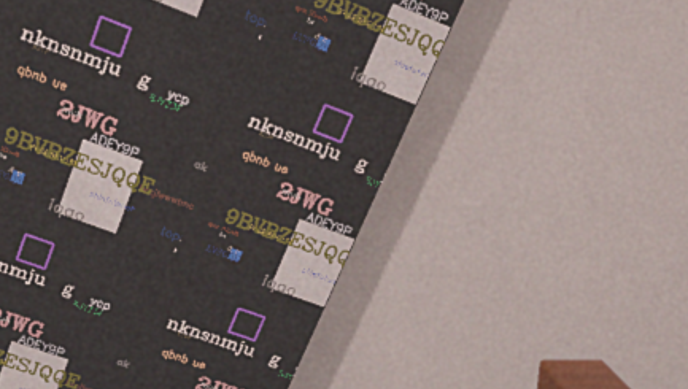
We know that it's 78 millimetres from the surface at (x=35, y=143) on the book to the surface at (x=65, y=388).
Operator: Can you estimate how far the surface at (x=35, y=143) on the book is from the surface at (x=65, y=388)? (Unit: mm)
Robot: 78
